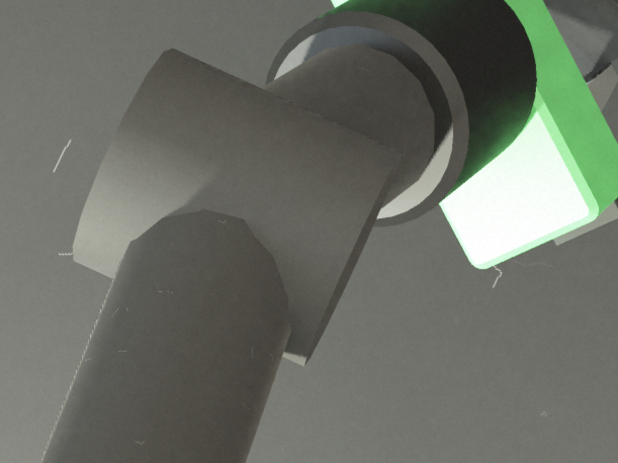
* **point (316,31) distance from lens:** 25.7 in
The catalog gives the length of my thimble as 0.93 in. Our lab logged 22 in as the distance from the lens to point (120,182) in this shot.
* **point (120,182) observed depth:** 22 in
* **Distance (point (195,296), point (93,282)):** 18.6 in
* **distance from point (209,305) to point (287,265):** 0.9 in
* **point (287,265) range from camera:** 21.9 in
